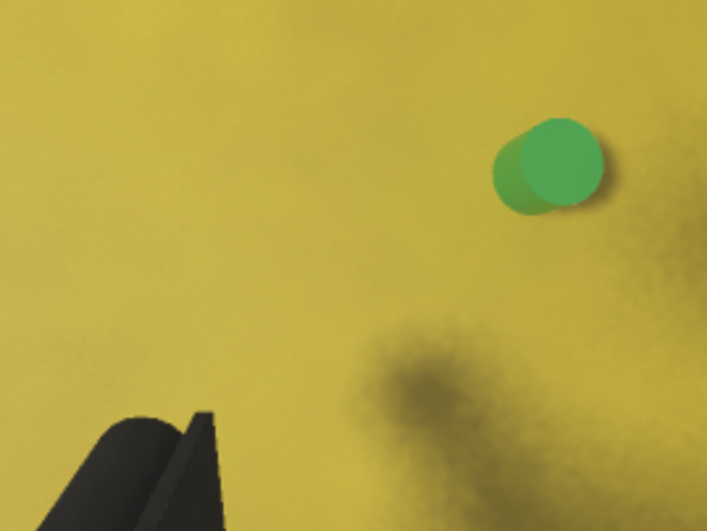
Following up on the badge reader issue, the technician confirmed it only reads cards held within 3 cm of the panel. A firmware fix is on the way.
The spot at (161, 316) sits 18 cm from the camera.
